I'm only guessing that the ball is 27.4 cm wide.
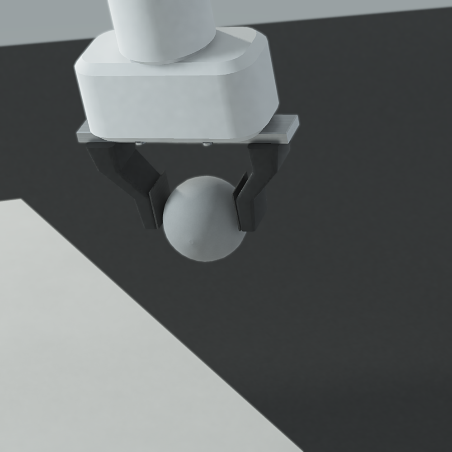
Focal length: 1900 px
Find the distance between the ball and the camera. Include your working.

Actual size ≈ 3.6 cm
Edges: (164, 229), (234, 211)
Apparent size = √((234 − 164)² + (229 − 211)²) = 72 px
Depth = focal length × actual size ÷ apparent size = 1900 × 3.6 ÷ 72 = 95.0 cm
